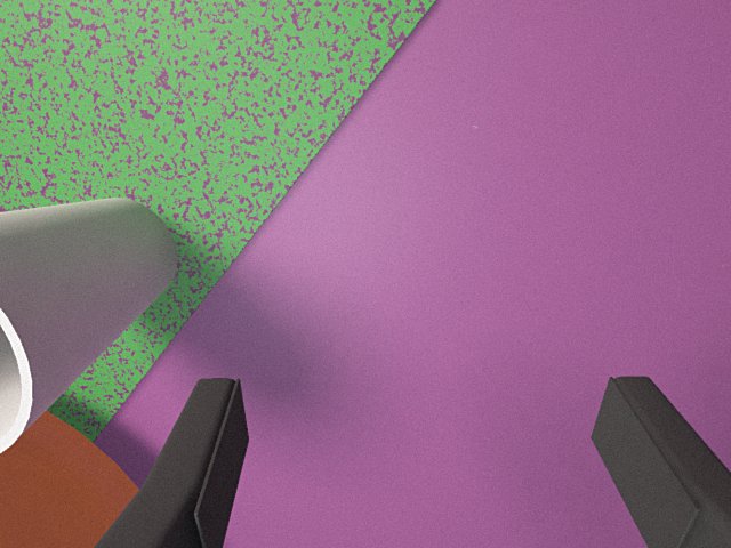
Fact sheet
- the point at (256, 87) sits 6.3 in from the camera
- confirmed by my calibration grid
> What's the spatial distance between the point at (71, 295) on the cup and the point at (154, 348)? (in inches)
3.2 in
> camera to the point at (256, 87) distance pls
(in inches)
According to the information above, 6.3 in.
